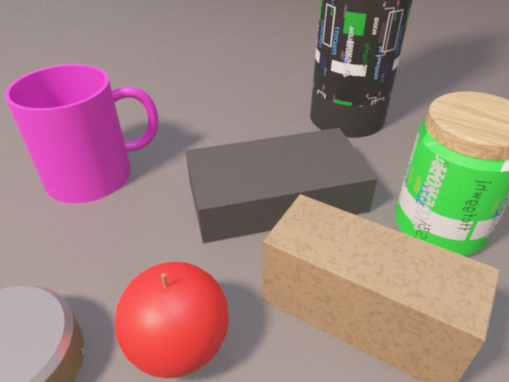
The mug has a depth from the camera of 35 cm.
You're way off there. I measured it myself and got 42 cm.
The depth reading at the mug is 42 cm.
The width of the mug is 14 cm.
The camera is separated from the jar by 35 cm.
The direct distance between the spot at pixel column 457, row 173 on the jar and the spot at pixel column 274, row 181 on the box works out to 17 cm.
